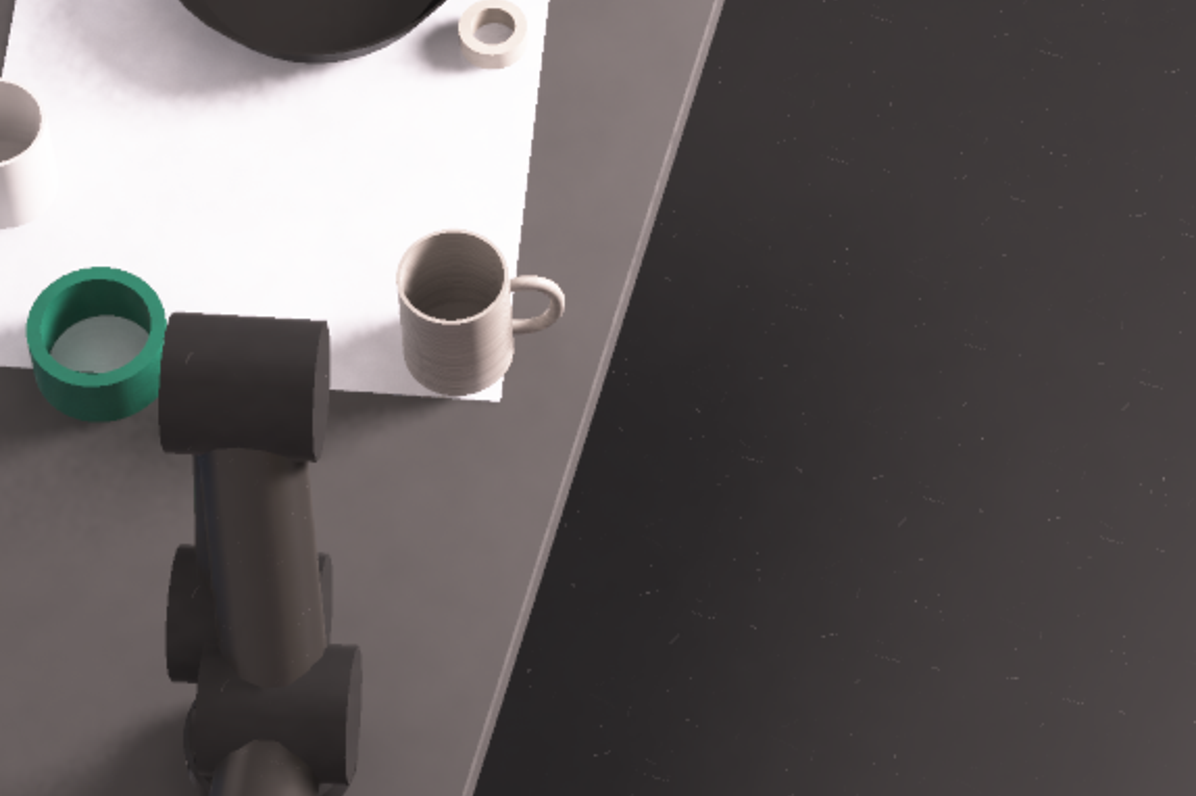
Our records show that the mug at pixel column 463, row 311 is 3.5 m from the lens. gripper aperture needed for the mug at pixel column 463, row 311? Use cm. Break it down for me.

Depth ≈ 350.0 cm (from the question)
Endpoints: (406, 252), (511, 357)
Apparent size = √((511 − 406)² + (357 − 252)²) = 148 px
Focal length ≈ 5100 px
Physical size = depth × apparent size / focal length = 350.0 × 148 / 5100 = 10.2 cm
